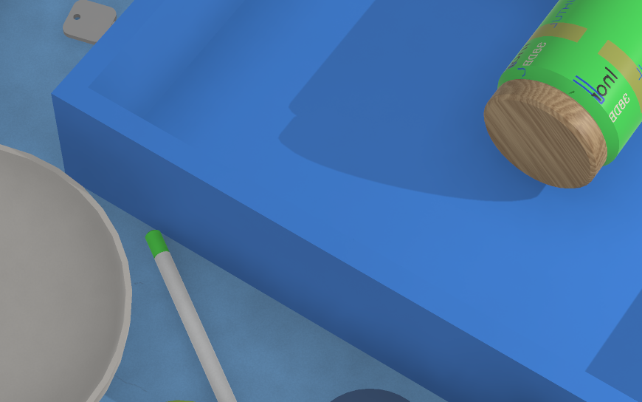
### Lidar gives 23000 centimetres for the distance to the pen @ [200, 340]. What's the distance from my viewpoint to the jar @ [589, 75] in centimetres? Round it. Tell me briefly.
111 centimetres, roughly.

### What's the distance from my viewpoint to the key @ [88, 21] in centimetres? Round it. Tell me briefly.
About 122 centimetres from the camera.

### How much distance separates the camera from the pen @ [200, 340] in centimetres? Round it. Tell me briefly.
Roughly 111 centimetres. The 23000 centimetres figure must have the wrong number or unit.

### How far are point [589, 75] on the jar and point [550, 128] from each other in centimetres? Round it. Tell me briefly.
Roughly 3 centimetres.

